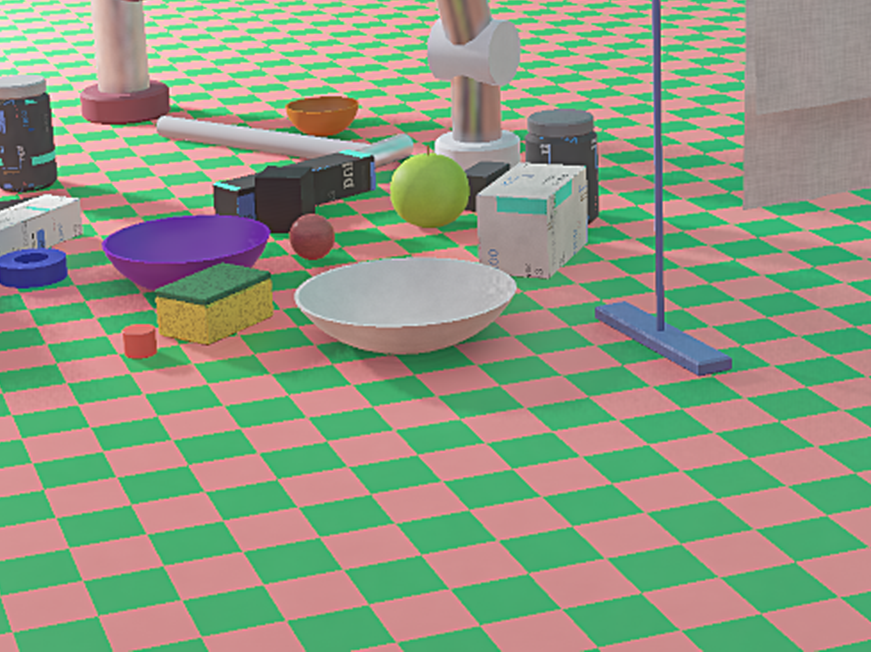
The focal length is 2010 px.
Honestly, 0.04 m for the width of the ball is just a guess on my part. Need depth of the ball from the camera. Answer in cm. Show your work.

Actual size ≈ 4.1 cm
Opposite edges: (289, 236), (333, 236)
Size in pixels = 333 - 289 = 44 px
Distance from the camera = focal length · actual size / size in pixels = 2010 · 4.1 / 44 = 187.3 cm
